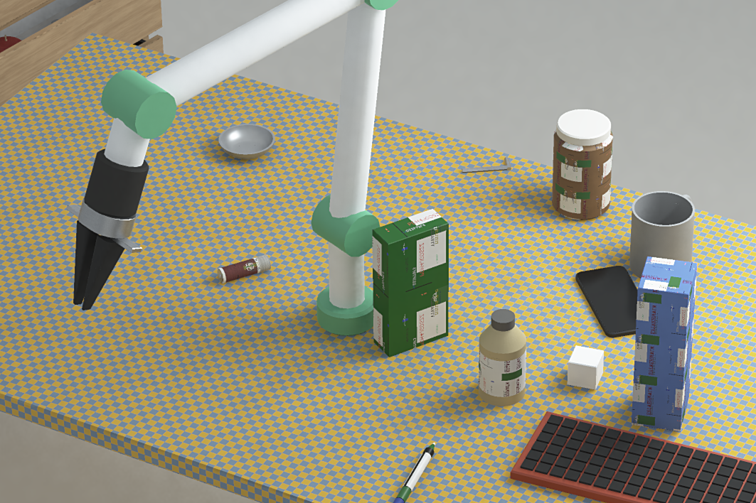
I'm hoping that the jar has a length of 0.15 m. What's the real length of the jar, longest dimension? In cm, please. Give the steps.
Depth ≈ 418.2 cm
Endpoints: (579, 219), (584, 109)
Span in the image = sqrt((584 - 579)^2 + (219 - 109)^2) = 110 px
Focal length ≈ 3050 px
Actual span = depth * span in the image / focal length = 418.2 * 110 / 3050 = 15.1 cm
